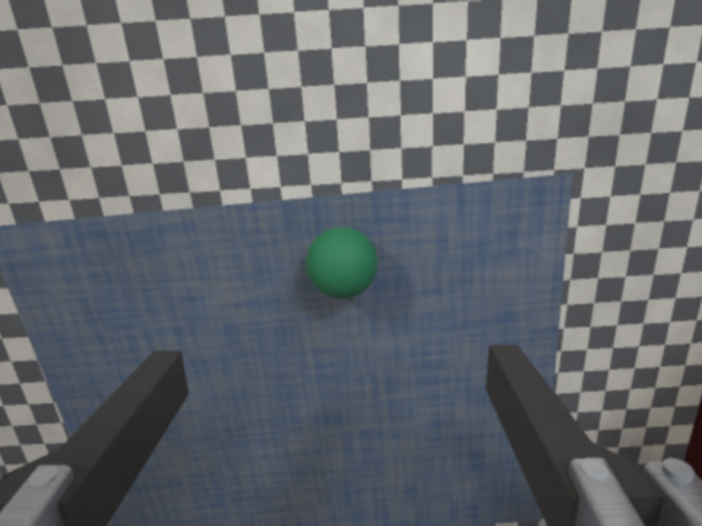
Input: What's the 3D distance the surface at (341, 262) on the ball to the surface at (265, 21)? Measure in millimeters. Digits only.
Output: 126
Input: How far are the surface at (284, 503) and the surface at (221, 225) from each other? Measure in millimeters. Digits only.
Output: 222
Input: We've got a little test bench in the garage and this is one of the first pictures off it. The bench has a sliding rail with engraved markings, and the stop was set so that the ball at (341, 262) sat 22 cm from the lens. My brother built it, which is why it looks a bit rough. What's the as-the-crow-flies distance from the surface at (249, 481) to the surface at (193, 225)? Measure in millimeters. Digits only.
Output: 197
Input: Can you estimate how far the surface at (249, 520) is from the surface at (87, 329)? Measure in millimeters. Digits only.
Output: 190
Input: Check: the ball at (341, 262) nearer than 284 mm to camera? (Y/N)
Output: Y.
